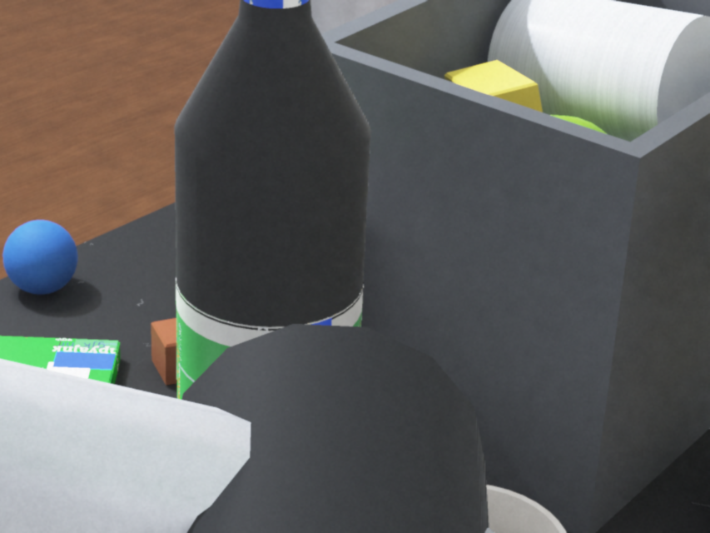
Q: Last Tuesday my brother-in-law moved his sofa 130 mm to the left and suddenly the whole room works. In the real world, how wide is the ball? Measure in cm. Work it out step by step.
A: Depth ≈ 107.3 cm
Opposite edges: (14, 231), (66, 283)
Span in pixels = sqrt((66 - 14)^2 + (283 - 231)^2) = 74 px
Focal length ≈ 1720 px
True span = depth * span in pixels / focal length = 107.3 * 74 / 1720 = 4.6 cm
